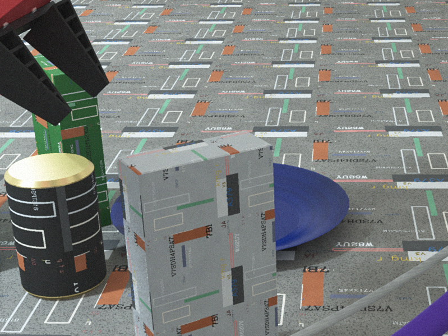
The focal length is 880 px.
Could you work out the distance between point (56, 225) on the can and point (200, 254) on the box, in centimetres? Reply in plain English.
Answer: Roughly 18.4 cm.
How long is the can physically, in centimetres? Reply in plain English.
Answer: Looks like 12.6 cm.
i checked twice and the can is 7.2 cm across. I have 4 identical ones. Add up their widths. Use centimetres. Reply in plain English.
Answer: It works out to 28.8 cm.
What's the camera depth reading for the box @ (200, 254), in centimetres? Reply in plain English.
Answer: The depth is 60 cm.
